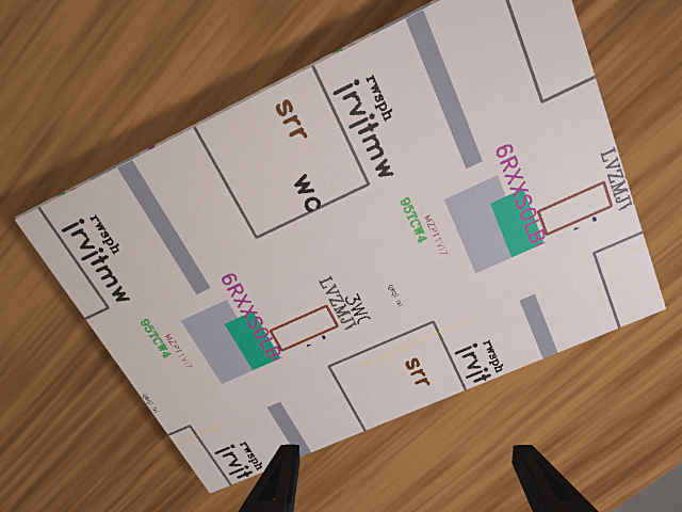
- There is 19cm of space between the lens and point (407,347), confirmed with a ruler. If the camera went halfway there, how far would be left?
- 9.5cm.
